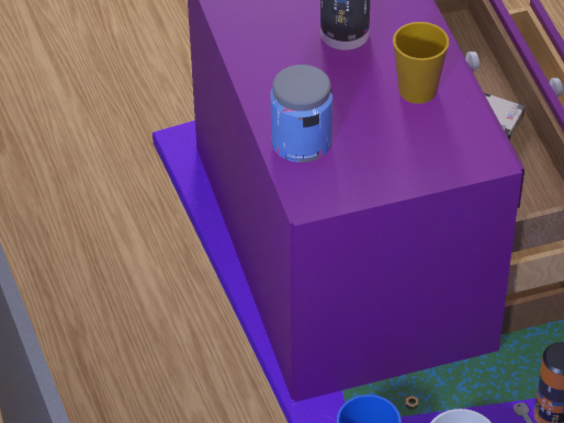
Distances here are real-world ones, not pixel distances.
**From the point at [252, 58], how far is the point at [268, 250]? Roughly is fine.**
Roughly 25 cm

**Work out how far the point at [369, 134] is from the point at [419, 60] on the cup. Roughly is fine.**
Roughly 11 cm

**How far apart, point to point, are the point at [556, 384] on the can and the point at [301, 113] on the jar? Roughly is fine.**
Roughly 50 cm

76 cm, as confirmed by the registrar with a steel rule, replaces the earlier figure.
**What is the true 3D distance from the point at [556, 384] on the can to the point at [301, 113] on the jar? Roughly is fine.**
76 cm

